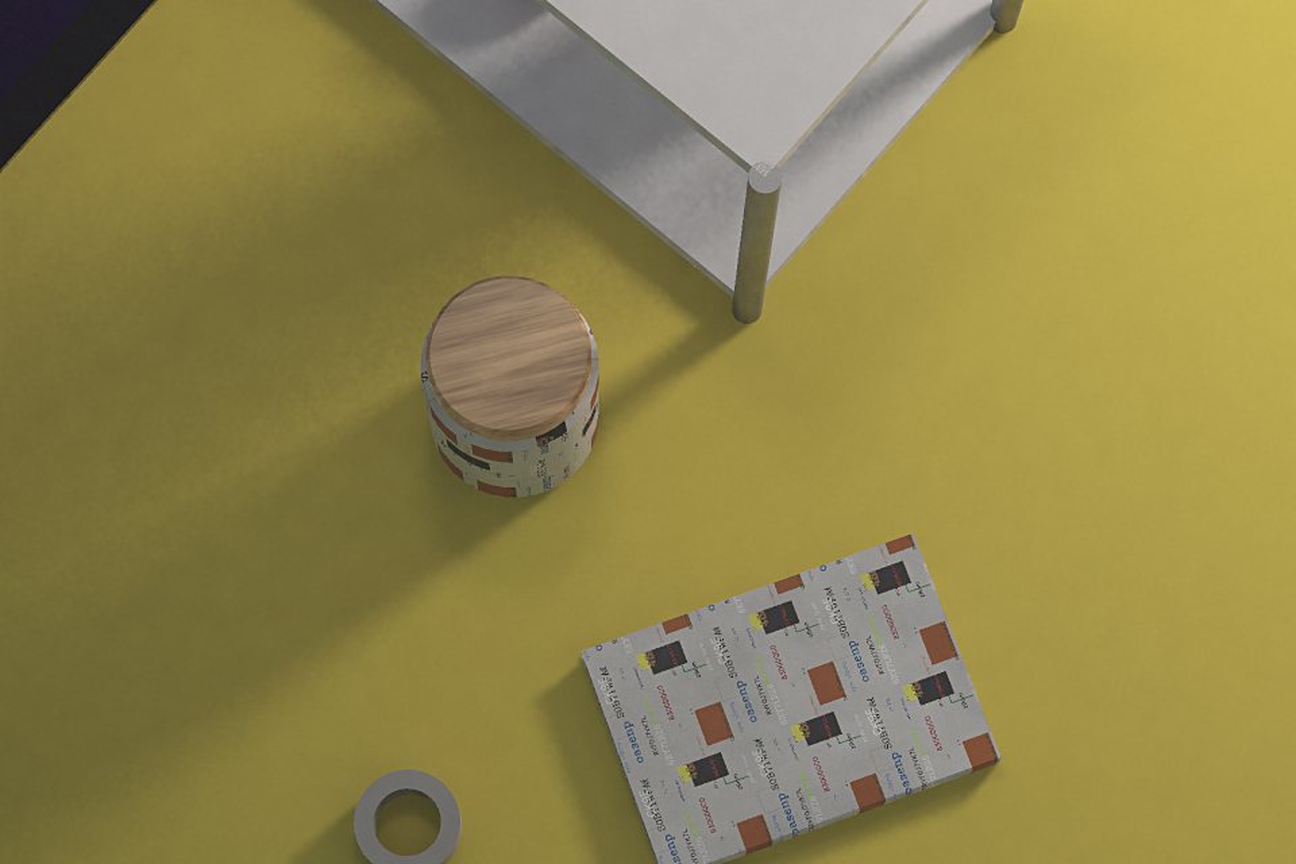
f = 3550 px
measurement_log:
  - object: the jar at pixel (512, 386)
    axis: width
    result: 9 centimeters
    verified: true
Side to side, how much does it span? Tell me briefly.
9 centimeters

